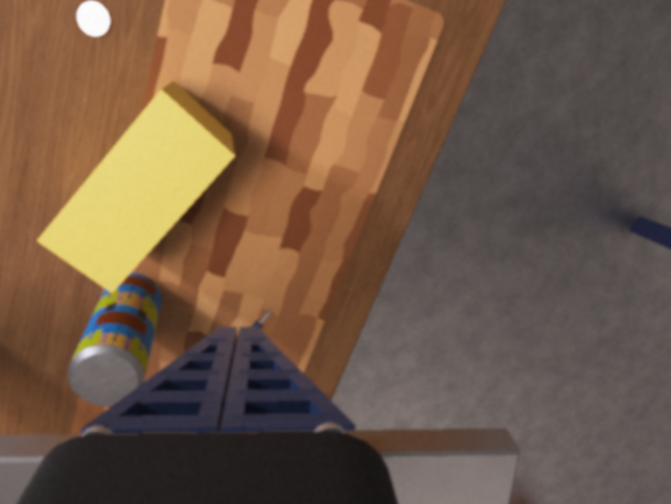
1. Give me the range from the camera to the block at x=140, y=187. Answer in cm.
33.5
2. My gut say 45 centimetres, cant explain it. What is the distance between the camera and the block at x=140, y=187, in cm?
33.5
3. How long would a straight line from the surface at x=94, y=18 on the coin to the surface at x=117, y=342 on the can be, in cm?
24.6
